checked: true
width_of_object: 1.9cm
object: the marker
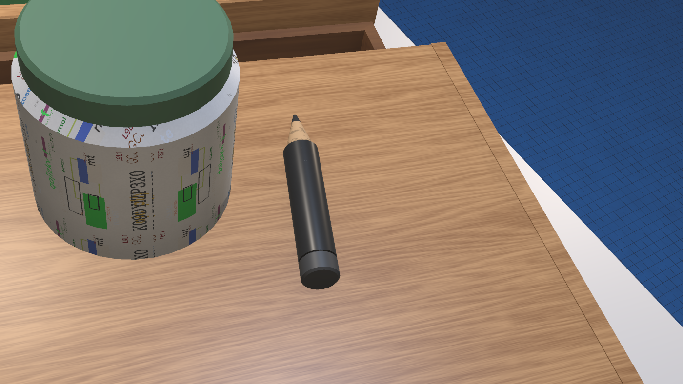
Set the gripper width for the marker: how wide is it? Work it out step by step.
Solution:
True size ≈ 1.9 cm (from the question)
So the width is 1.9 cm.
